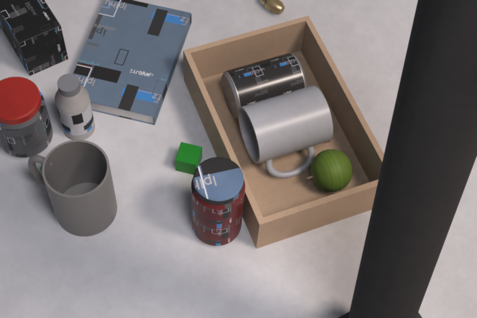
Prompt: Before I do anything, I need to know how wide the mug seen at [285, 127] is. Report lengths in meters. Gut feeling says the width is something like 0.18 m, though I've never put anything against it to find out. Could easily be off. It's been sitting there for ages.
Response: 0.13

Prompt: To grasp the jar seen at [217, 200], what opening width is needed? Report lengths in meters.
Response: 0.07

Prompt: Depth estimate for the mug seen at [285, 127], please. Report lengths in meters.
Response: 1.11

